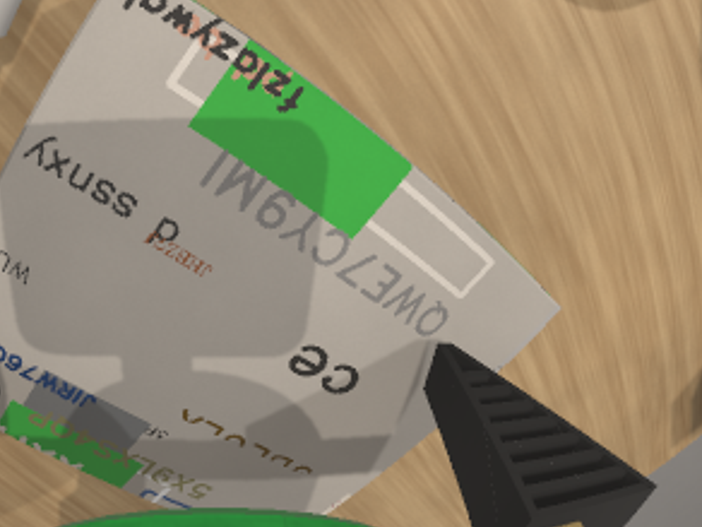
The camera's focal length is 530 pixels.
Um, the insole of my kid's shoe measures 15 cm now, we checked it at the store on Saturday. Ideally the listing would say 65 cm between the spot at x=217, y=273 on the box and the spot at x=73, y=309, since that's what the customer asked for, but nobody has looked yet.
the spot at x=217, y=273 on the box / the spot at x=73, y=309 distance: 3 cm
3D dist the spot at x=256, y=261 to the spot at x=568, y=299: 11 cm
